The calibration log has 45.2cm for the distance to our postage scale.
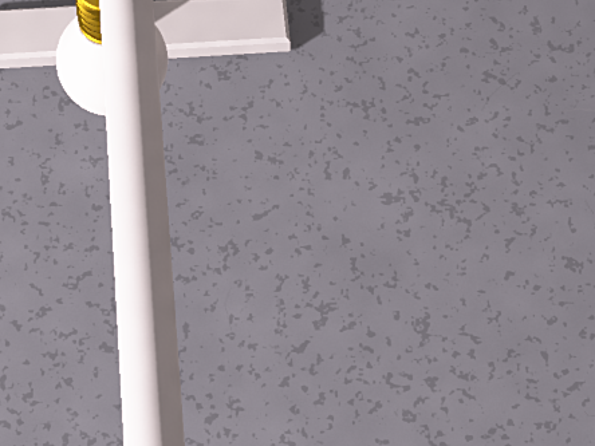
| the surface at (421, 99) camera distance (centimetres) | 97.3 |
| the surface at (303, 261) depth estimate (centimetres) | 92.7 |
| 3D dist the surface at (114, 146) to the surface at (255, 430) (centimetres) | 43.9 |
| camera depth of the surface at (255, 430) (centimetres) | 88.5 |
